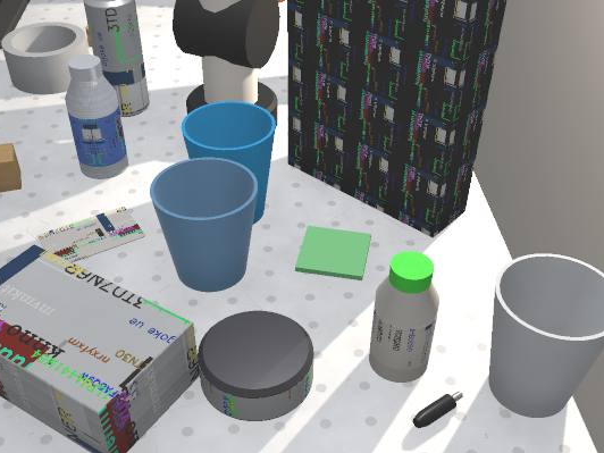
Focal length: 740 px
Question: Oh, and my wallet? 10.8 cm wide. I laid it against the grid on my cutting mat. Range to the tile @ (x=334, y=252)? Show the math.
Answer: True span ≈ 5.8 cm
Edges: (301, 248), (365, 257)
Apparent span = √((365 − 301)² + (257 − 248)²) = 65 px
Distance = focal length × true span / apparent span = 740 × 5.8 / 65 = 66.0 cm
